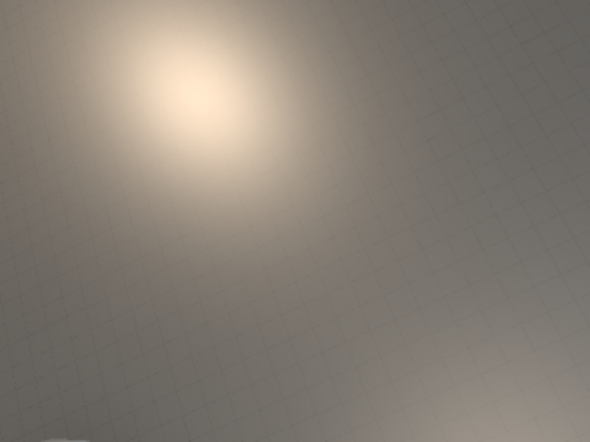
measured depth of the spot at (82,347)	386 millimeters
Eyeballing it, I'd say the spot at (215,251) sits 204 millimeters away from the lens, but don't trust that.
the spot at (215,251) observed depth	376 millimeters
